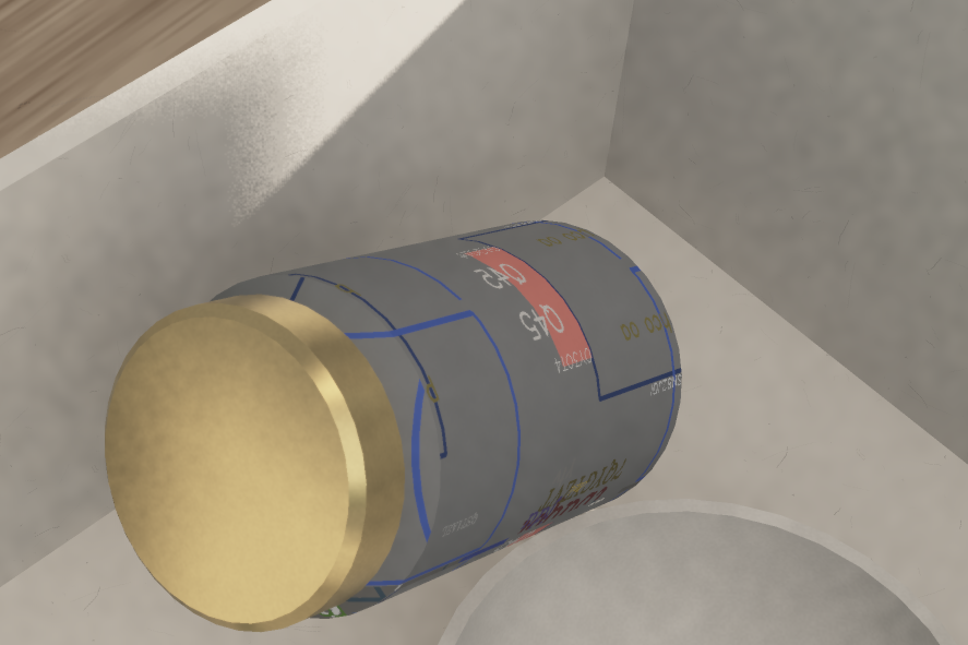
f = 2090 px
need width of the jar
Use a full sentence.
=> Edge to edge, the jar spans 58 mm.
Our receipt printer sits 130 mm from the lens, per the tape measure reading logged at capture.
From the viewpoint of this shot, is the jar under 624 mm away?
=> Yes.
